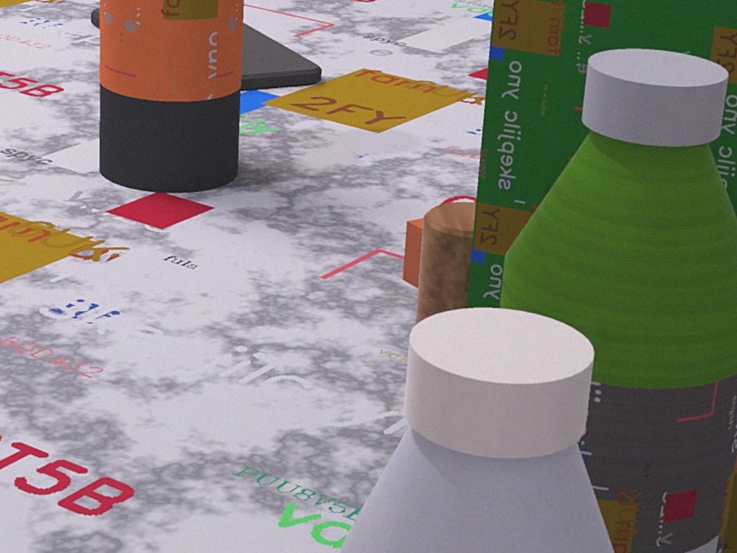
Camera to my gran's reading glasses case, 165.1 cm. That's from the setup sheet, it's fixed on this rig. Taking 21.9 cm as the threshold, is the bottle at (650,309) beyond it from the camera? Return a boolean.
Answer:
True
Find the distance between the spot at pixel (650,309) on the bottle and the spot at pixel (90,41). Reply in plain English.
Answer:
They're about 65 cm apart.
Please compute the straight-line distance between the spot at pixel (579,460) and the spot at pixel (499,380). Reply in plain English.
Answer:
They're about 2.7 cm apart.
